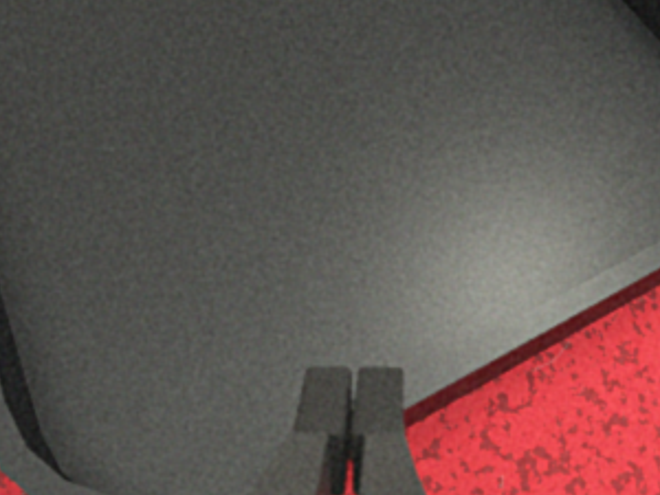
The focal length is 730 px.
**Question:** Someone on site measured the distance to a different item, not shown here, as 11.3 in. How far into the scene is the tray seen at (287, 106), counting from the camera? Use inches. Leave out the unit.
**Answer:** 10.7

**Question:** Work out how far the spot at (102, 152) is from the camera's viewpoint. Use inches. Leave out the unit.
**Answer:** 10.2

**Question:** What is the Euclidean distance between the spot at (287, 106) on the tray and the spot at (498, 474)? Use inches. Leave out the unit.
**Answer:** 5.7

